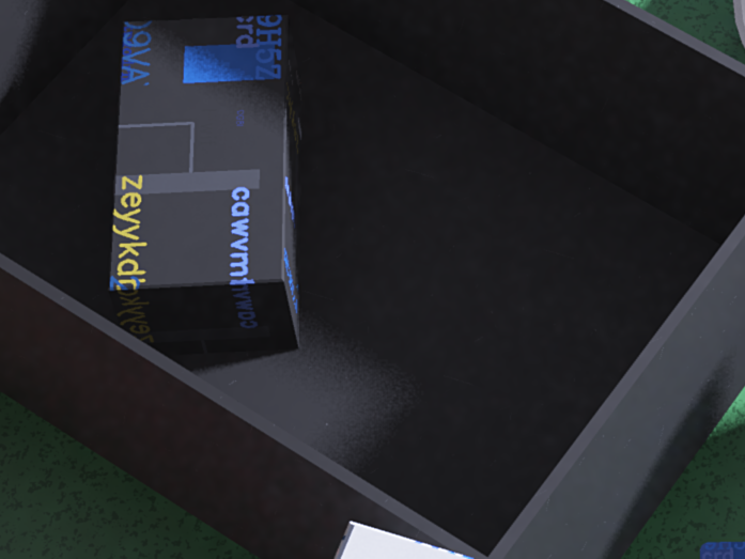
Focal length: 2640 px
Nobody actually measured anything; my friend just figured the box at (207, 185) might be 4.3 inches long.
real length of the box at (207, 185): 4.9 inches
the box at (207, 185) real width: 2.6 inches
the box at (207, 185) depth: 37.2 inches
